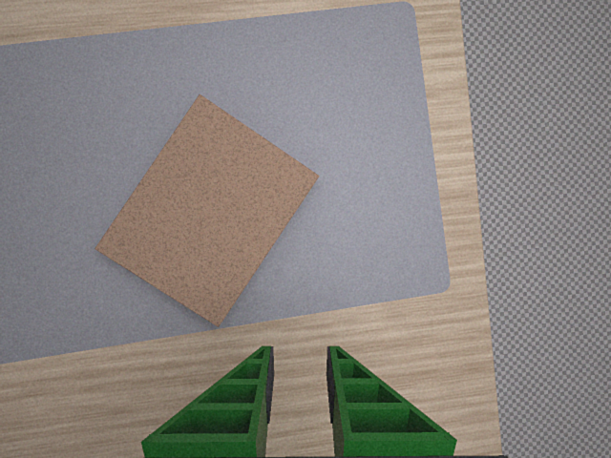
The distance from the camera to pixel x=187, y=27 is 0.28 metres.
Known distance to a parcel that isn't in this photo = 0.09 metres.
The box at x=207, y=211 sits 0.26 metres from the camera.
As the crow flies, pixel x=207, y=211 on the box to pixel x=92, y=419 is 0.2 metres.
